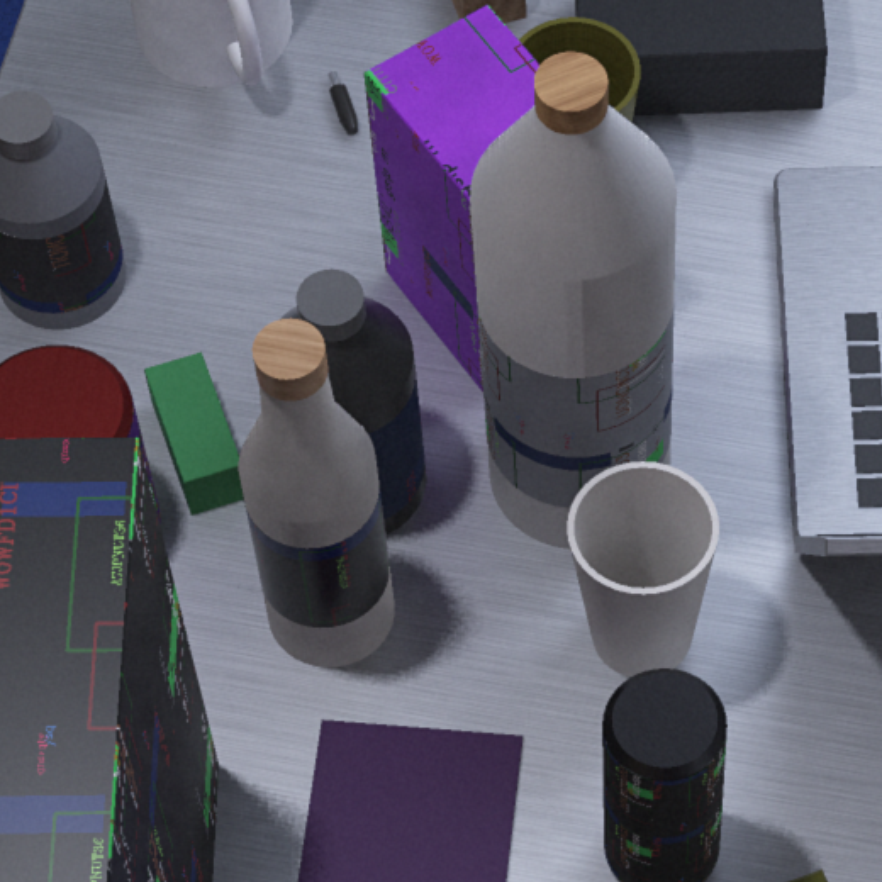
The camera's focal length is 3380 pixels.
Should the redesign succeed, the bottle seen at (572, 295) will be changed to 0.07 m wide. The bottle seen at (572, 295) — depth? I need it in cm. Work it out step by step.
Physical span ≈ 8.5 cm
Endpoints: (477, 301), (674, 301)
Apparent span = 674 - 477 = 197 px
Distance = focal length × physical span / apparent span = 3380 × 8.5 / 197 = 145.8 cm
